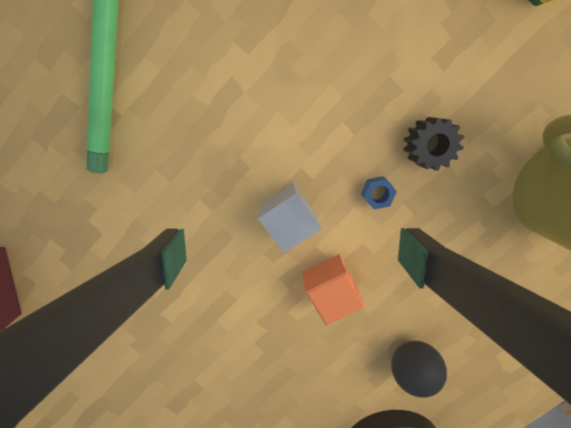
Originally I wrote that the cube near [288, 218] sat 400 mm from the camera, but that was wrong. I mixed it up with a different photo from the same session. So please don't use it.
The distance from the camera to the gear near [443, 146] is 226 mm.
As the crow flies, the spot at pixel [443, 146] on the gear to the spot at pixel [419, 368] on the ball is 157 mm.
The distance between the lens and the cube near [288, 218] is 217 mm.
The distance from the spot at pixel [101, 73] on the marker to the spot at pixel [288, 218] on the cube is 140 mm.
